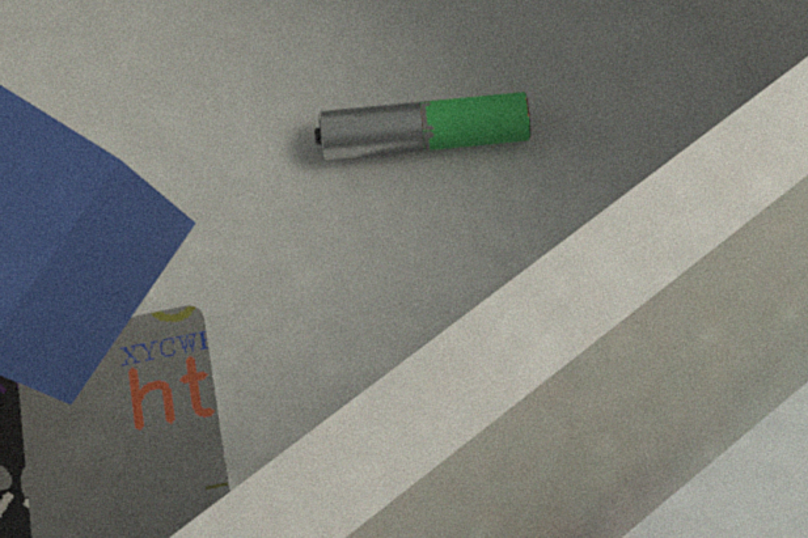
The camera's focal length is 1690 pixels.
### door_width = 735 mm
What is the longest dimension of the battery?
45 mm.

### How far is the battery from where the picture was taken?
352 mm.

